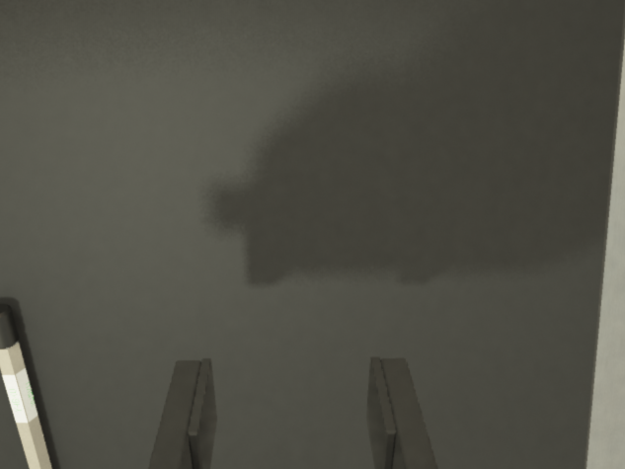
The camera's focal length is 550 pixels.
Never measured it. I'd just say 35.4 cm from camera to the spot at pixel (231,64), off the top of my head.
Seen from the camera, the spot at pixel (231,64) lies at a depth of 15.8 cm.
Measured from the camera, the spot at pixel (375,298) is 19.7 cm away.
